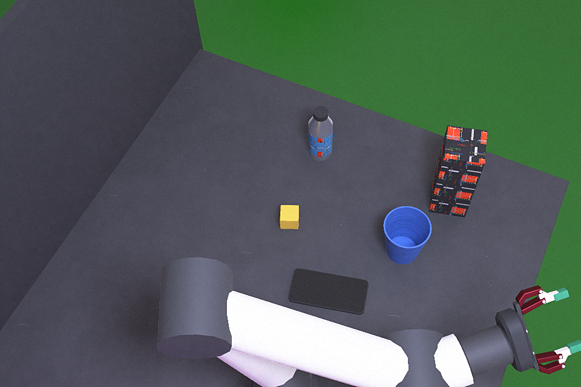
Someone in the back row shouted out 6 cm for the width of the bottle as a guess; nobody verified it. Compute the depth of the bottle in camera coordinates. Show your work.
Actual size ~ 5.0 cm
Opposite edges: (308, 133), (332, 133)
Size in the image = 332 - 308 = 24 px
Focal length ~ 720 px
Distance from the camera = focal length * actual size / size in the image = 720 * 5.0 / 24 = 150.0 cm
